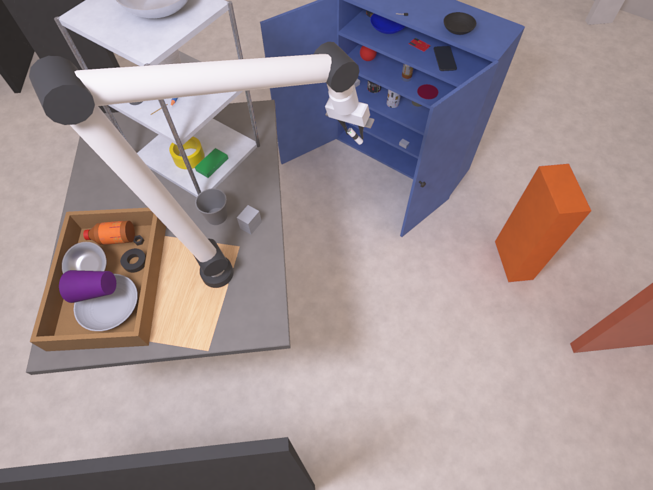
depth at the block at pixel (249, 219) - 130.5 centimetres
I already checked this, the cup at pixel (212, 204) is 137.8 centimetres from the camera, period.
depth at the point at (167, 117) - 110.6 centimetres
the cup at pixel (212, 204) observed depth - 137.8 centimetres
